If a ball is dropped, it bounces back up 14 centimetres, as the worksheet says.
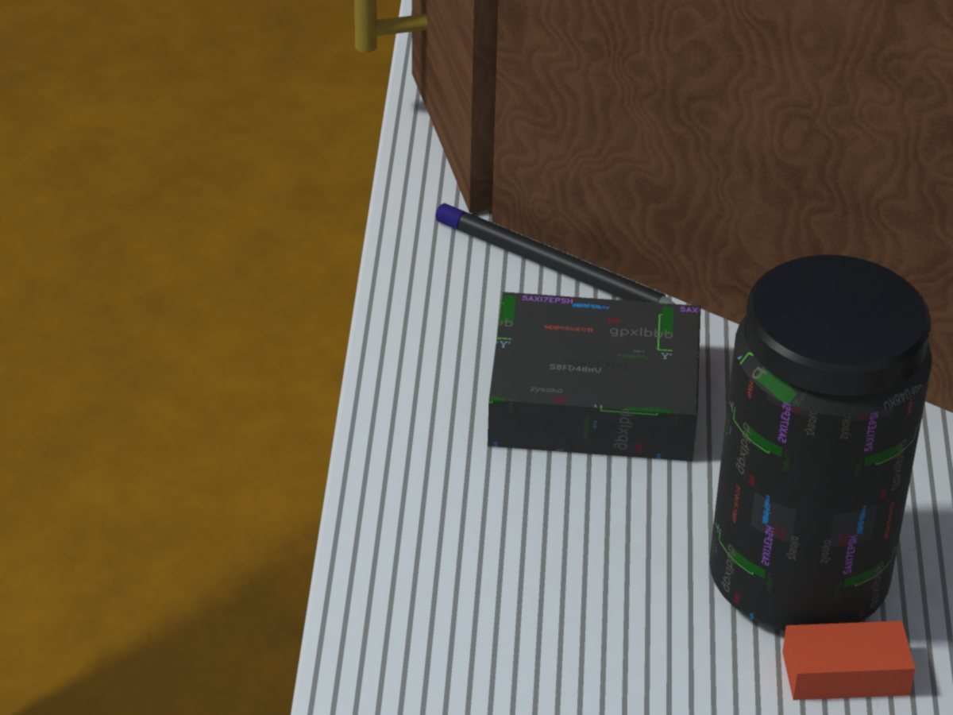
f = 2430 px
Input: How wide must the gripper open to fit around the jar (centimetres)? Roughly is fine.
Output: Approx. 7 centimetres
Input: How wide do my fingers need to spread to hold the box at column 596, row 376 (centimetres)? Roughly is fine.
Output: Approx. 9 centimetres
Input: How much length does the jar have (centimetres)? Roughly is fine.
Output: Approx. 15 centimetres
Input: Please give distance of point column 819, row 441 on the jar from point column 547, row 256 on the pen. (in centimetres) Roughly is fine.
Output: Approx. 27 centimetres
